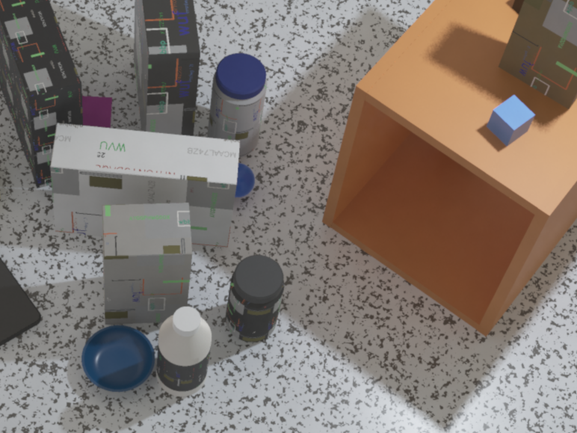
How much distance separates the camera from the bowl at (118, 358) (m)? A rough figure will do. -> 1.7 m.
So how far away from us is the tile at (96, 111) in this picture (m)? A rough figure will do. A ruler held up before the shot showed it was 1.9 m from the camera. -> That's given as 1.9 m.
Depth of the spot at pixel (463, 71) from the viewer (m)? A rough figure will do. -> That's 1.6 m.
